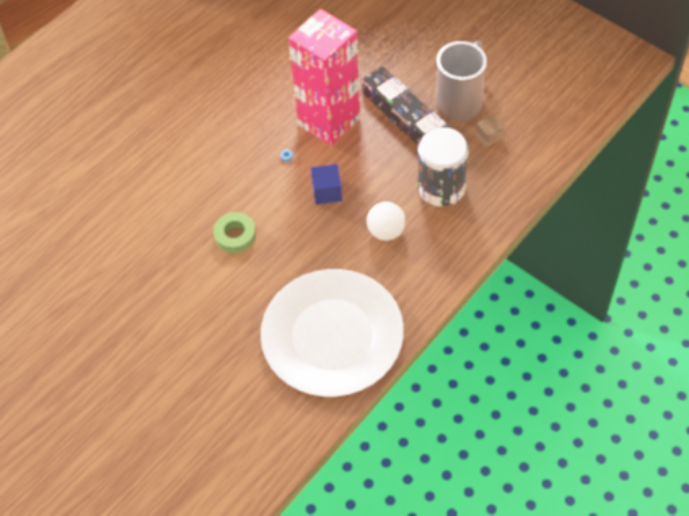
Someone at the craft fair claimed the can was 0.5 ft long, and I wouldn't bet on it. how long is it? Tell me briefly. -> The longest visible dimension of the can is 0.4 ft.
